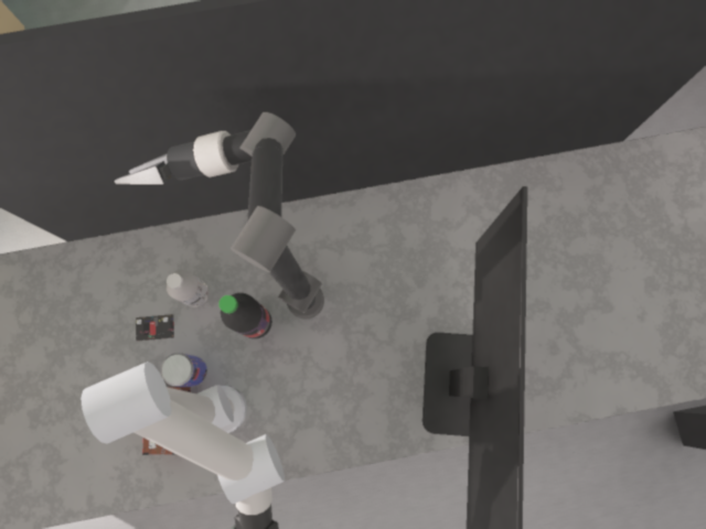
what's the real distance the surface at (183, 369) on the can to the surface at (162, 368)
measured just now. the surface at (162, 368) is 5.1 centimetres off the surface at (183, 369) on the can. 5.1 centimetres
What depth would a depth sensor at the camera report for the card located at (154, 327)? 160.6 centimetres from the camera.
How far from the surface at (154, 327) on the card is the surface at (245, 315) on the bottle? It comes to 39.6 centimetres.
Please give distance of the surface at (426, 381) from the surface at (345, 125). Straight line: 77.9 centimetres.
